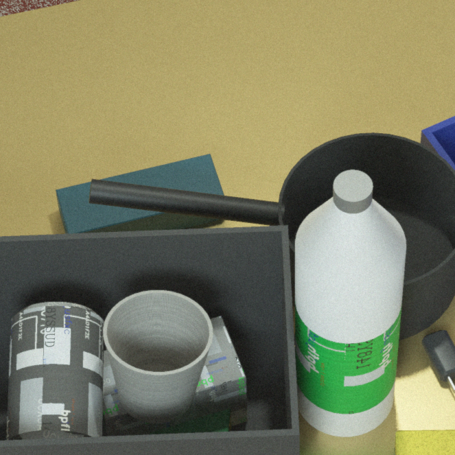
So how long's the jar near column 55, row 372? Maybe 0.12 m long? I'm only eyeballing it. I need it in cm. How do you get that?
Depth ≈ 162.3 cm
Edges: (54, 438), (57, 302)
Apparent size = √((57 - 54)² + (438 - 302)²) = 136 px
Focal length ≈ 2000 px
Actual size = depth · apparent size / focal length = 162.3 · 136 / 2000 = 11.0 cm
